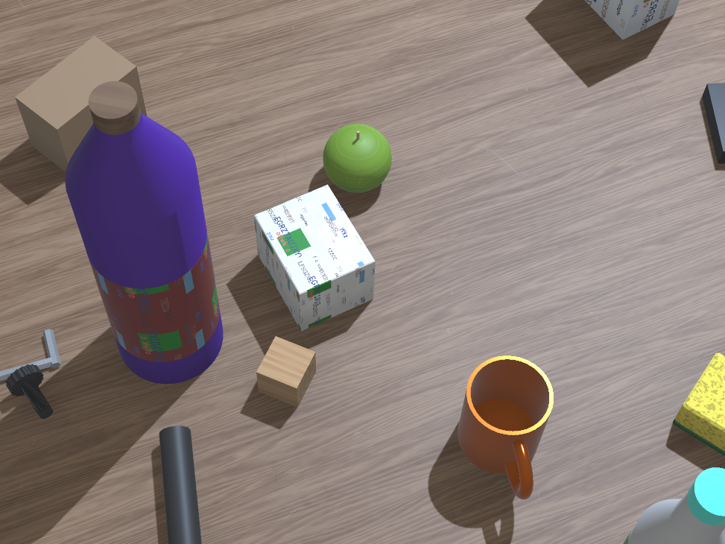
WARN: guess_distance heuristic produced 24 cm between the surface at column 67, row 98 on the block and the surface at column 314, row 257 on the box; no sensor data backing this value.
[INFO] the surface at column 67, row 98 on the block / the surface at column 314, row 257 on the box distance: 27 cm
